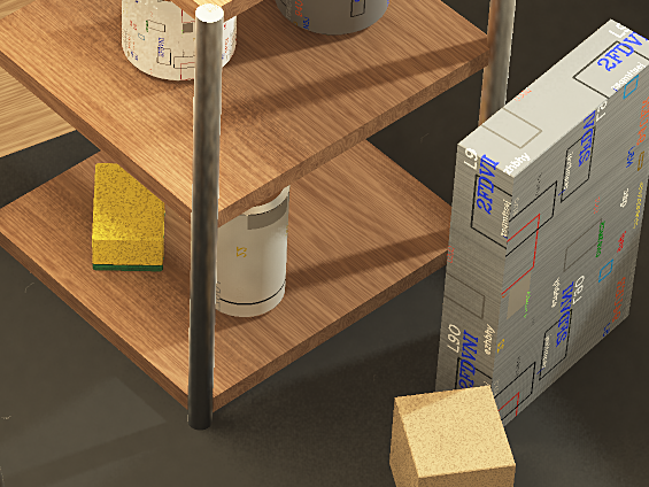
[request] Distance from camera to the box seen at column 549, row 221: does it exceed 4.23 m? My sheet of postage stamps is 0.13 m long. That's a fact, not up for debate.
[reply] no
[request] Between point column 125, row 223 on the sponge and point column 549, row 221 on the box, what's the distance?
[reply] 0.37 m
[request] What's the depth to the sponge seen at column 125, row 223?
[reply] 2.84 m
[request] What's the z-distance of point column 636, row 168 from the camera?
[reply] 2.73 m
